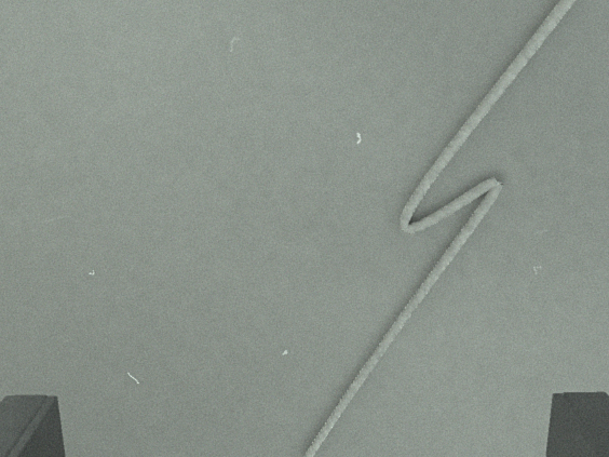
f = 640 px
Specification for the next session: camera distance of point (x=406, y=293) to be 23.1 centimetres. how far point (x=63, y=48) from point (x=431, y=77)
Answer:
Roughly 12.1 centimetres.
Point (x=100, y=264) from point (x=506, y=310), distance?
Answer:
Roughly 14.8 centimetres.
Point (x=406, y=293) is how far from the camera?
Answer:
Roughly 21.2 centimetres.
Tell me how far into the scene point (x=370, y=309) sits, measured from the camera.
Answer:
Roughly 21.8 centimetres.
